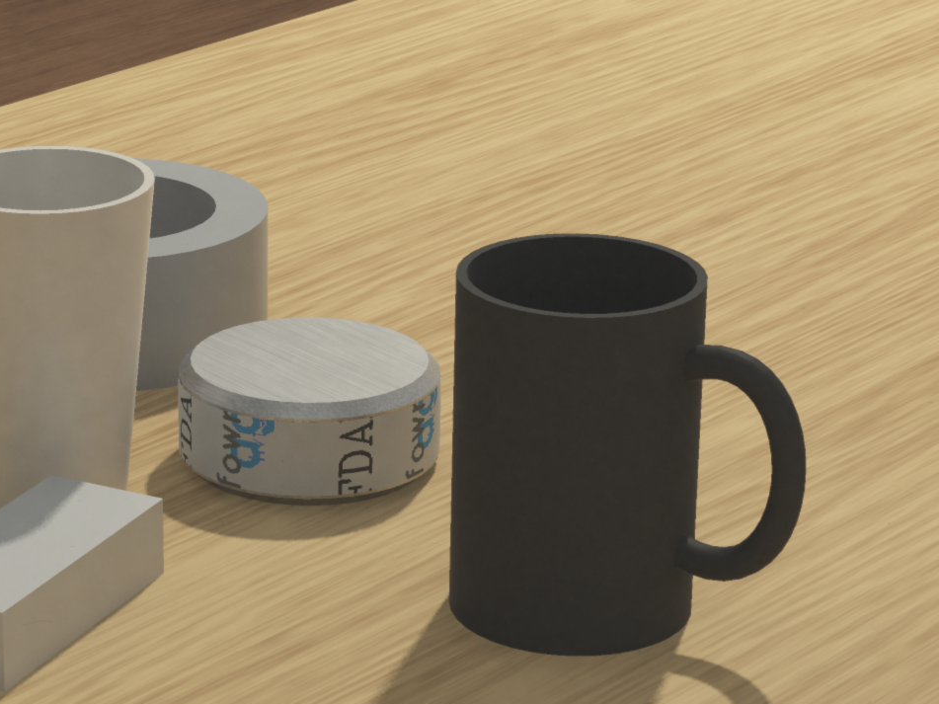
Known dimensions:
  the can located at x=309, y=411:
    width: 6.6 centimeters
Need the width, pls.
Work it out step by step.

Physical size = 6.6 cm, as given
There's nothing to calculate: the width is 6.6 cm.
